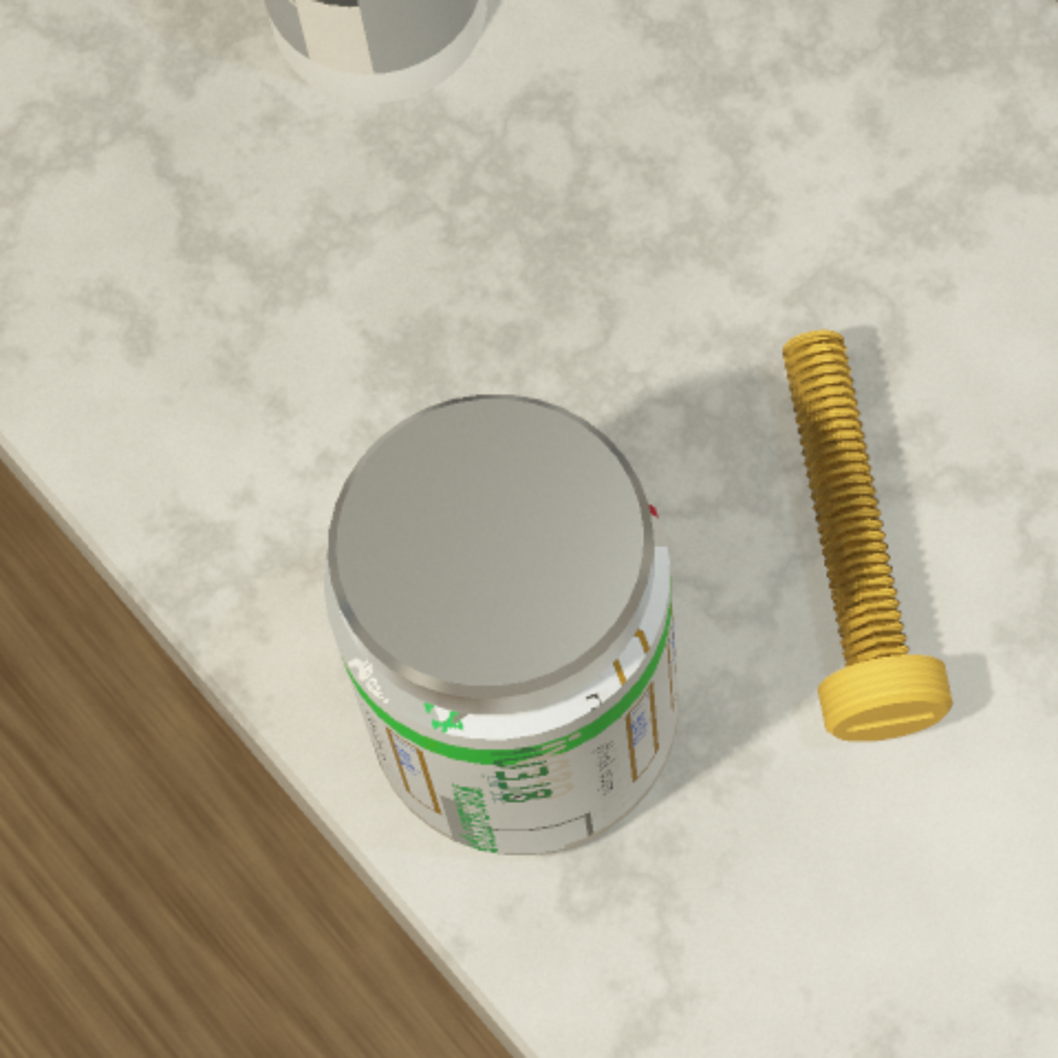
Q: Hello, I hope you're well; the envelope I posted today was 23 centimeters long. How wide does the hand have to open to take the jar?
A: ~7 centimeters
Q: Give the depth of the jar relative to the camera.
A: ~68 centimeters
